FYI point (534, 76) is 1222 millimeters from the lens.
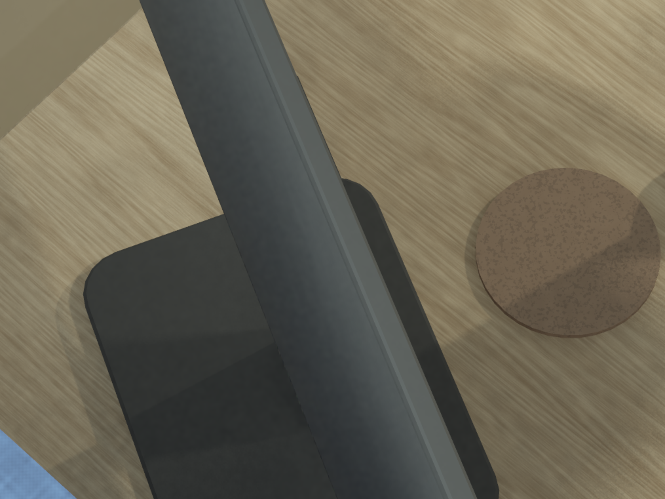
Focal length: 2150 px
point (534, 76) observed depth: 1222 millimeters.
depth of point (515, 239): 1175 millimeters.
